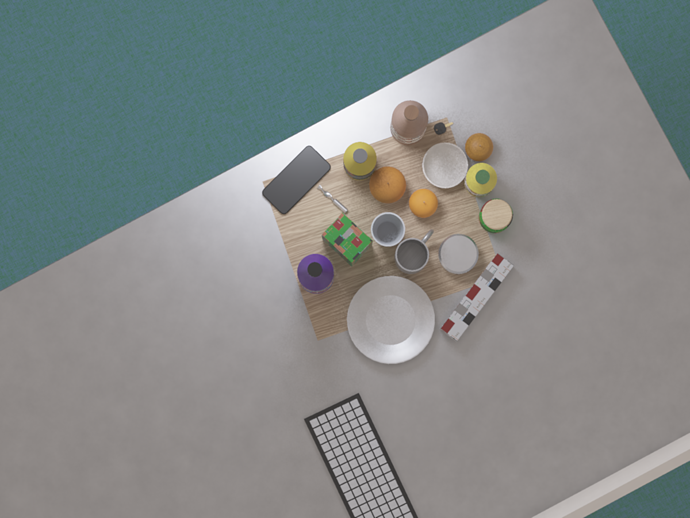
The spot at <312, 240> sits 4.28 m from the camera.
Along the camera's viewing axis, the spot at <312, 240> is 4.28 m out.
